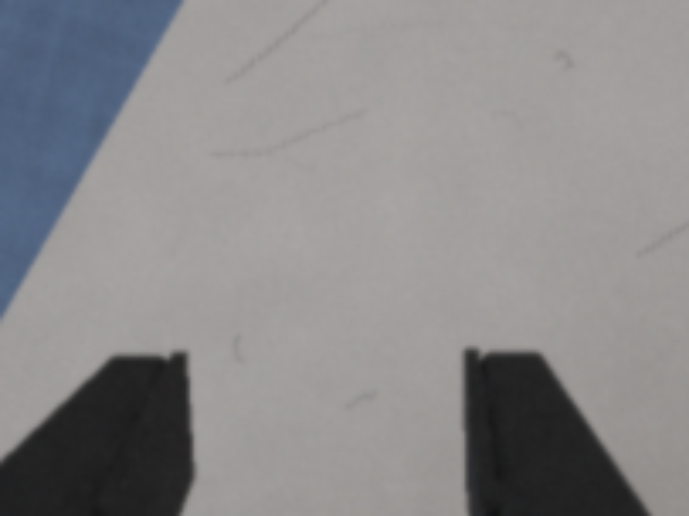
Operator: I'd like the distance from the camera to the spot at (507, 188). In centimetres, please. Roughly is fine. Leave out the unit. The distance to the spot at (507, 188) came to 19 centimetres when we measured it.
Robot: 19
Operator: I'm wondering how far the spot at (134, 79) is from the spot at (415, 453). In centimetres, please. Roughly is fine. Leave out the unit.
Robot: 8
